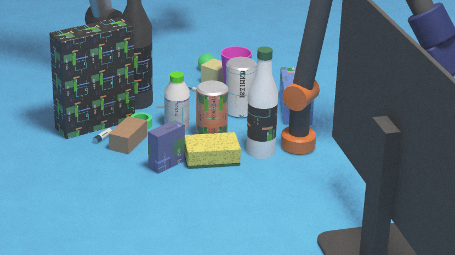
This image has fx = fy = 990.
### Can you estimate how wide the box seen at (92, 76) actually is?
0.18 m

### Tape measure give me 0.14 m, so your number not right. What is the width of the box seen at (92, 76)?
0.14 m

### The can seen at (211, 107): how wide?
0.05 m

